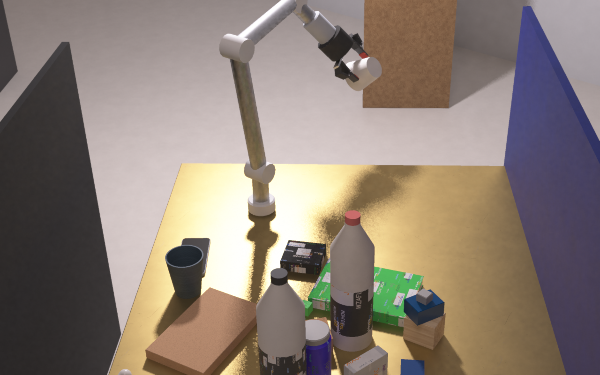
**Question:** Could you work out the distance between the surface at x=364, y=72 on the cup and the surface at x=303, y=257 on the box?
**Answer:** About 0.64 m

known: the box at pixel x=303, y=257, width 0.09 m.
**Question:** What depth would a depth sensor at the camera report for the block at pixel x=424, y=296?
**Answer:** About 1.57 m

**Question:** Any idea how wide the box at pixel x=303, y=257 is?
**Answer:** 0.09 m

